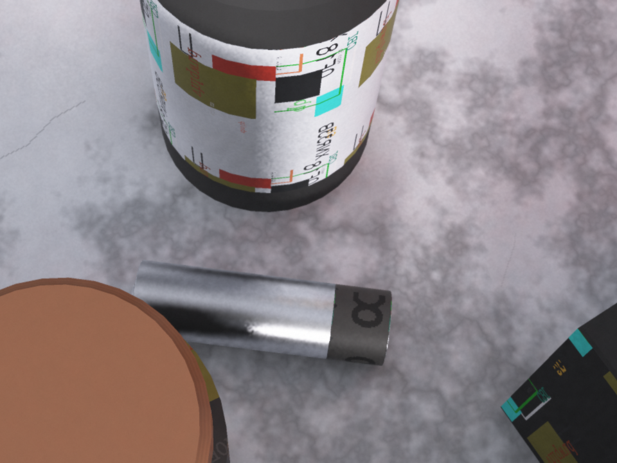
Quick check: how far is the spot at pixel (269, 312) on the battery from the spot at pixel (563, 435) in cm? 8.2 cm
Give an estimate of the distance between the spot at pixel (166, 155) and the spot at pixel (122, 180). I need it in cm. 1.5 cm
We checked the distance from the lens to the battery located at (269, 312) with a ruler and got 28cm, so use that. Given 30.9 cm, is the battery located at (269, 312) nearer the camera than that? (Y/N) Y
